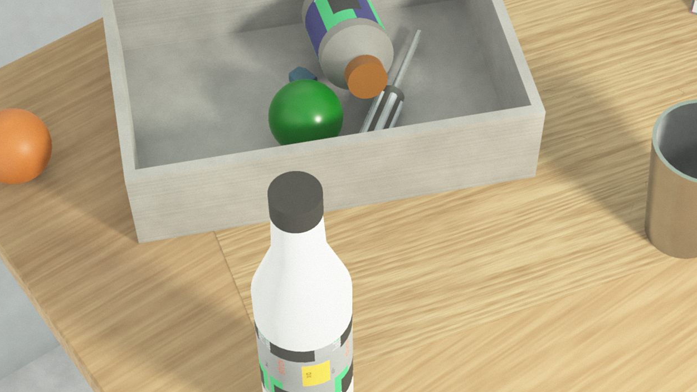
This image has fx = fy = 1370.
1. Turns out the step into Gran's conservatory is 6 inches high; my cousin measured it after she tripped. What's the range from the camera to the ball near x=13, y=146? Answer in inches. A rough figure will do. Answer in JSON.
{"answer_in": 39}
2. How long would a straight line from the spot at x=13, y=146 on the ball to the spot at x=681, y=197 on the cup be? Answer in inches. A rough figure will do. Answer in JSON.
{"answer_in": 19}
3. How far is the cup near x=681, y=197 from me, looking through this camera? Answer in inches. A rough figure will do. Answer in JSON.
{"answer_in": 36}
